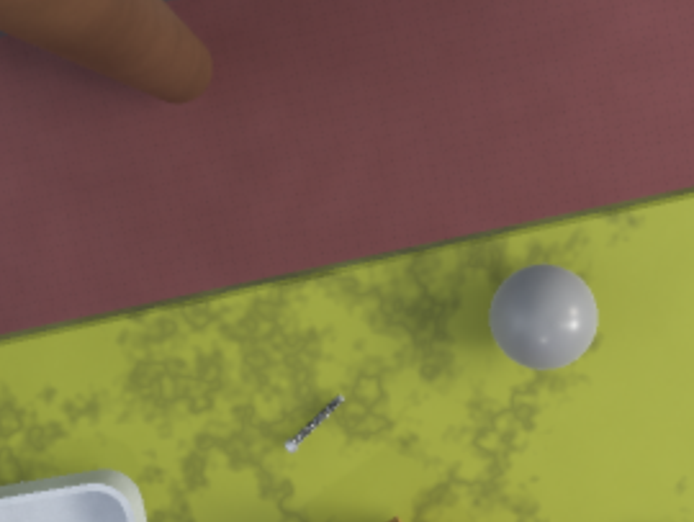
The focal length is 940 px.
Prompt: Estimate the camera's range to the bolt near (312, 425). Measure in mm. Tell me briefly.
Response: Looks like 398 mm.

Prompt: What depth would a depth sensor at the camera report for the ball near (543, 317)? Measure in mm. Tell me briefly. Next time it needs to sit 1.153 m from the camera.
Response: 358 mm from the camera.

